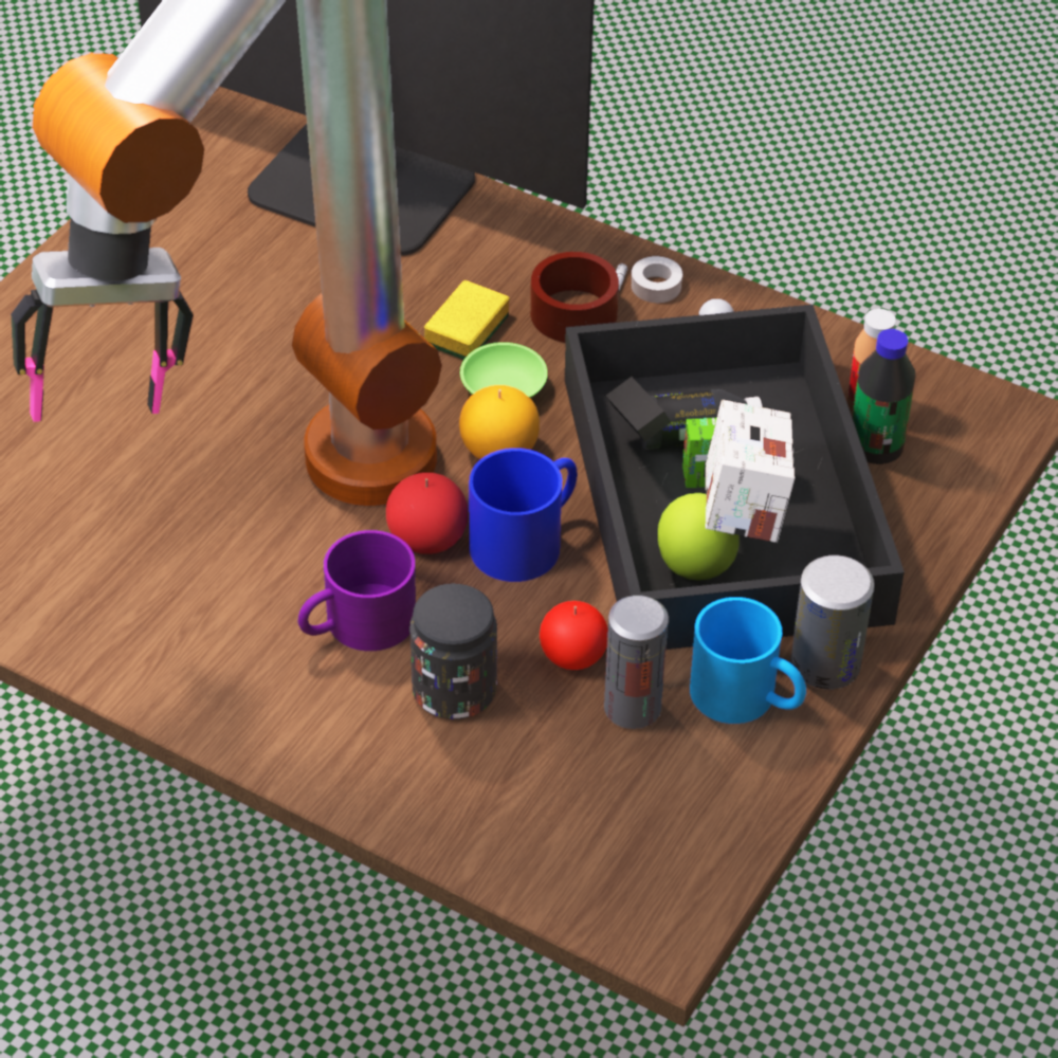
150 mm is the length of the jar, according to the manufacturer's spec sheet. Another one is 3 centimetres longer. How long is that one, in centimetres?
18 centimetres.
